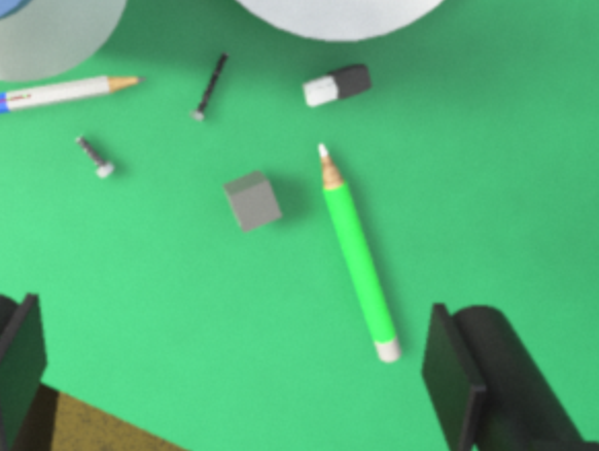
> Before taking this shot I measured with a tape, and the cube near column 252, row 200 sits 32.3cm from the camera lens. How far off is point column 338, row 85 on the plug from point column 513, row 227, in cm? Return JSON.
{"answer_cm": 16.3}
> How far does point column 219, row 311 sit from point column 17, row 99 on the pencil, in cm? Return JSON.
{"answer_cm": 16.9}
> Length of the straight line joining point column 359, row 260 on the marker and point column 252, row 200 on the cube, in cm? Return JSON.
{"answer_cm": 8.1}
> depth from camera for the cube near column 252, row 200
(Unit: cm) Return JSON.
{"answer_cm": 32.3}
